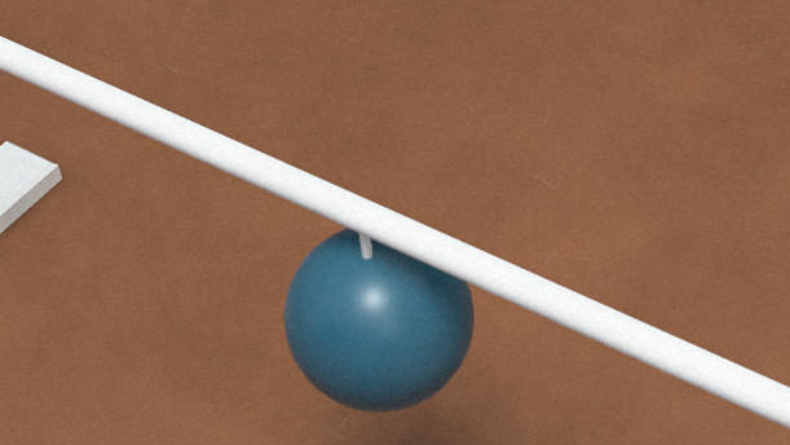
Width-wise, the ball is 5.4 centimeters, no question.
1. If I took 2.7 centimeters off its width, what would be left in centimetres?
2.7 centimeters
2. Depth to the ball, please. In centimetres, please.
48.6 centimeters
